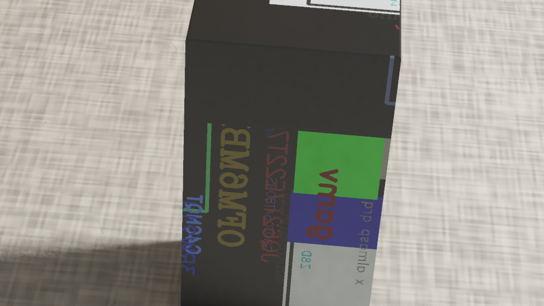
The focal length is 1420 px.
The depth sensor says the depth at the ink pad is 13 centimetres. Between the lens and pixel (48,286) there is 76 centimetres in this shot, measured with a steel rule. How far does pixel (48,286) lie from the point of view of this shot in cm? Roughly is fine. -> 76
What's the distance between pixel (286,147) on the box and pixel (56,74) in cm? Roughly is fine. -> 29
